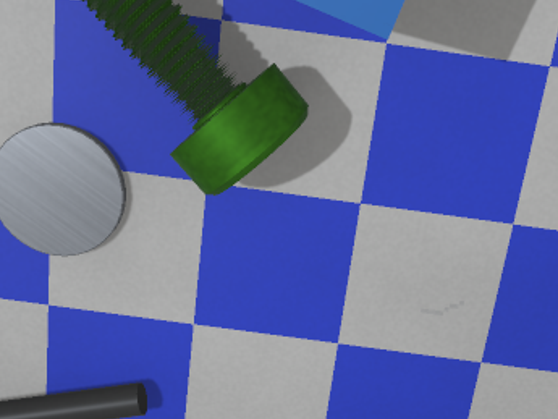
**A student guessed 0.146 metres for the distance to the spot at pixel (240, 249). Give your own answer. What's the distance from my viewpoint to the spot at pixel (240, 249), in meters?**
0.125

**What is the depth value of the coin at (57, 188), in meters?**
0.122

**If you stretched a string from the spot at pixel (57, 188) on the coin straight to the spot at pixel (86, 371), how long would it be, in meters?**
0.032

